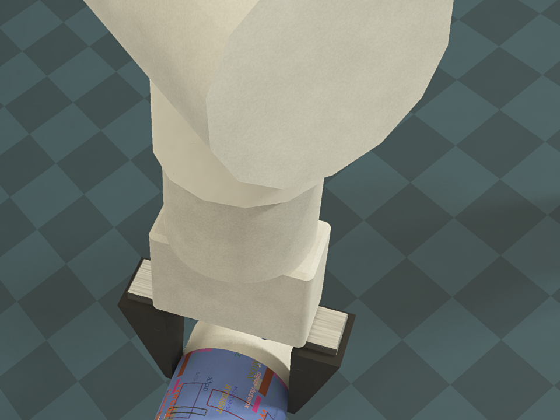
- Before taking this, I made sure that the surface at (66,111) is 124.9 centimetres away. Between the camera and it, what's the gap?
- 124.9 centimetres.
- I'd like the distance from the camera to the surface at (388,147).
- 111.5 centimetres.
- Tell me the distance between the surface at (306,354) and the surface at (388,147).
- 56.5 centimetres.
